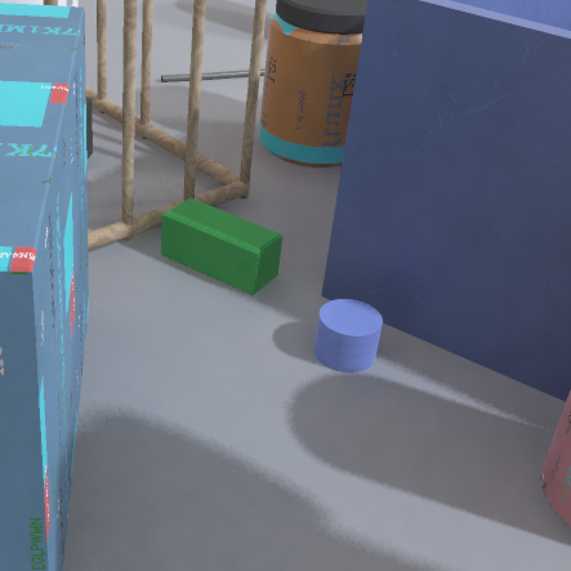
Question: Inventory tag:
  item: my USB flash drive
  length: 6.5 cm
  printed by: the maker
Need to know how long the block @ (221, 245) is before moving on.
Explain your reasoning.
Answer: Distance ≈ 51.0 cm
Endpoints: (162, 222), (277, 268)
Span in pixels = √((277 - 162)² + (268 - 222)²) = 124 px
Focal length ≈ 910 px
True span = distance × span in pixels / focal length = 51.0 × 124 / 910 = 6.9 cm
